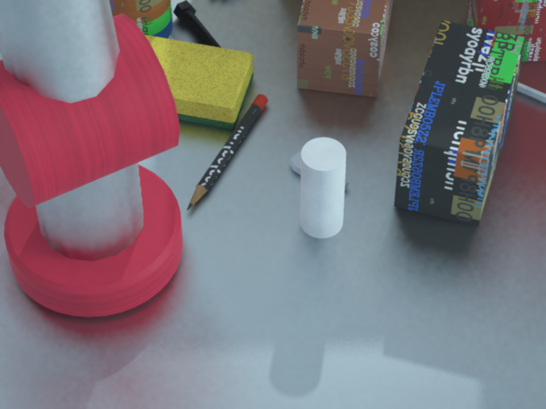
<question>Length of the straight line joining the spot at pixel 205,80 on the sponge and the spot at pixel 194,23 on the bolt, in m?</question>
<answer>0.085 meters.</answer>
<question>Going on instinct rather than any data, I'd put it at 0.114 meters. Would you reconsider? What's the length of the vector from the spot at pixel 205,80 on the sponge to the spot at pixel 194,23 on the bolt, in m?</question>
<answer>0.085 meters.</answer>
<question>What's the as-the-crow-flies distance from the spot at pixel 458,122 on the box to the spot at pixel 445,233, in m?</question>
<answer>0.089 meters.</answer>
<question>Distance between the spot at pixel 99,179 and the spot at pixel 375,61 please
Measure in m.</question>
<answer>0.287 meters.</answer>
